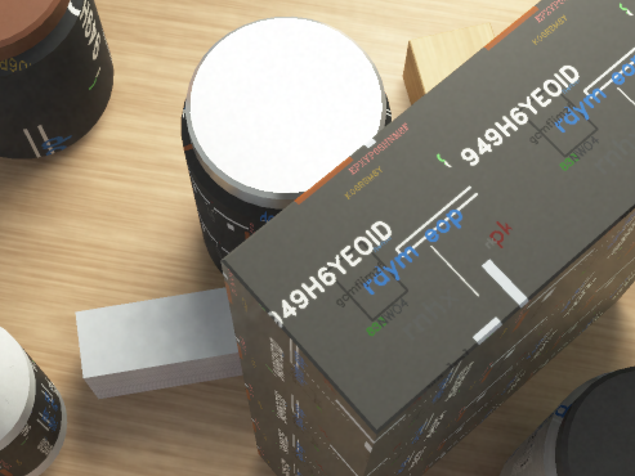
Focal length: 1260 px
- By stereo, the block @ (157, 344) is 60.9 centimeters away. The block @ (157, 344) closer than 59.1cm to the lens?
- No.
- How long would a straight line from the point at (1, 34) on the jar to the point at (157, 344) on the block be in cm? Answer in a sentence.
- It comes to 16.3cm.
